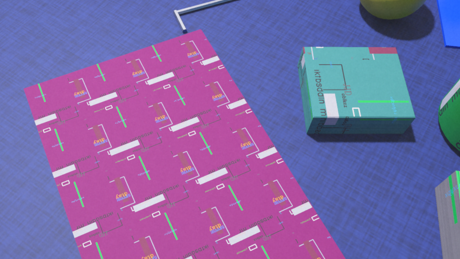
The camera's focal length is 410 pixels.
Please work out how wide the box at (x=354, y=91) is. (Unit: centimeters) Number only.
8.9

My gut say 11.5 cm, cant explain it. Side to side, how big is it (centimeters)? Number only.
8.9

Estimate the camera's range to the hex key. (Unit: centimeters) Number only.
42

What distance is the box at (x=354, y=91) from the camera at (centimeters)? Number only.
34.7

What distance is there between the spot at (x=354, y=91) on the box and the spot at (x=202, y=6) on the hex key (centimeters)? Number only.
18

